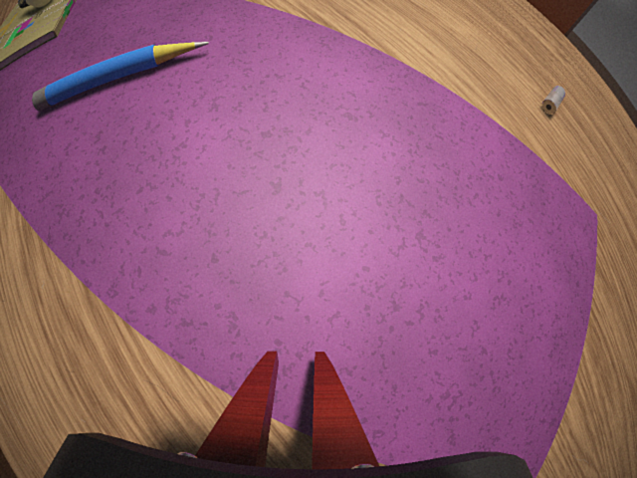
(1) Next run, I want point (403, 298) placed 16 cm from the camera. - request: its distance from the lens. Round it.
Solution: Point (403, 298) sits about 12 cm away.
